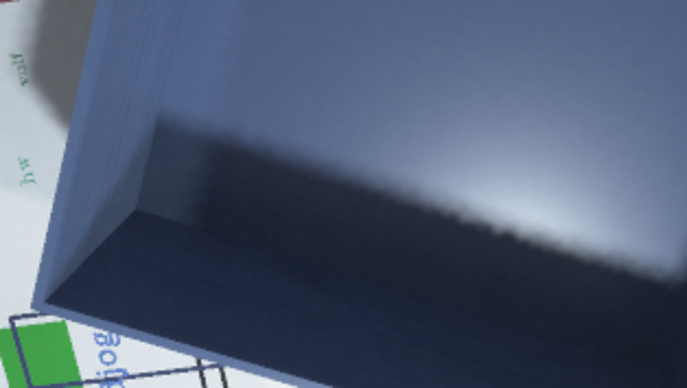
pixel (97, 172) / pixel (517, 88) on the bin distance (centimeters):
13.8
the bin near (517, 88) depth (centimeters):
33
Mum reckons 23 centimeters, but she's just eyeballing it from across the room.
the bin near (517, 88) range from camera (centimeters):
33
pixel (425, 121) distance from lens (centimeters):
33.7
